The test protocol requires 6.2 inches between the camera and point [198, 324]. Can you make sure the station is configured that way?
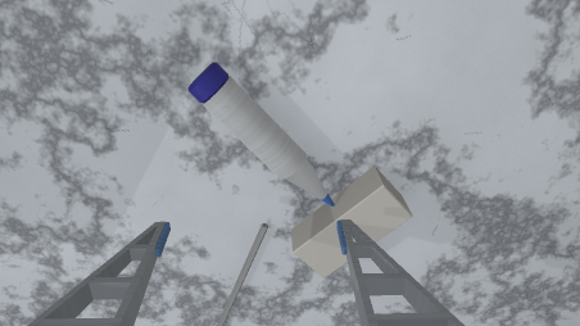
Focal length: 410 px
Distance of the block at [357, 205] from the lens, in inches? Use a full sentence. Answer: The distance from the camera to the block at [357, 205] is 7.5 inches.
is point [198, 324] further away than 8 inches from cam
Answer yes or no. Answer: Yes.
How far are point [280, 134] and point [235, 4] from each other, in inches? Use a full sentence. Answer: Taking depth into account, point [280, 134] and point [235, 4] are 2.2 inches apart.
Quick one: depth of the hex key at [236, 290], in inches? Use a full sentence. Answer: The range from the camera to the hex key at [236, 290] is 9.1 inches.
